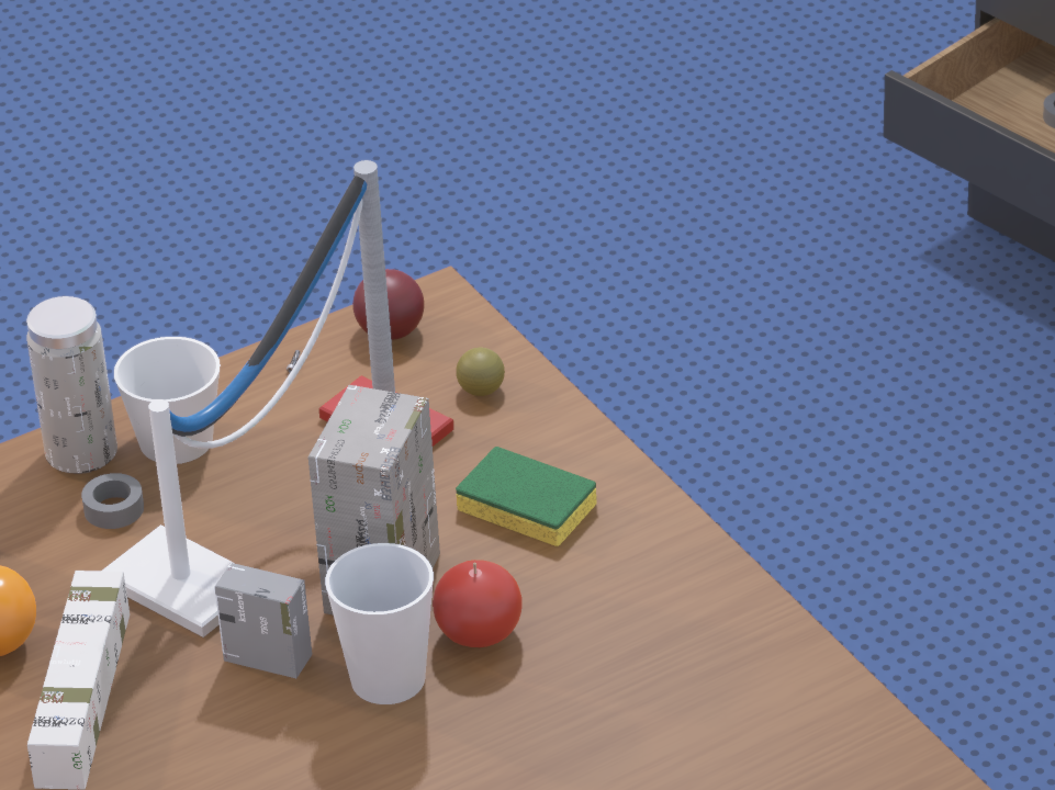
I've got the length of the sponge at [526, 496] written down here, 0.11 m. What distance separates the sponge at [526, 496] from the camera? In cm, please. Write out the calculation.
Actual span = 11.0 cm (your figure)
Edges: (468, 475), (584, 516)
Span in the image = √((584 − 468)² + (516 − 475)²) = 123 px
Focal length ≈ 3830 px
Distance = focal length × actual span ÷ span in the image = 3830 × 11.0 ÷ 123 = 342.5 cm
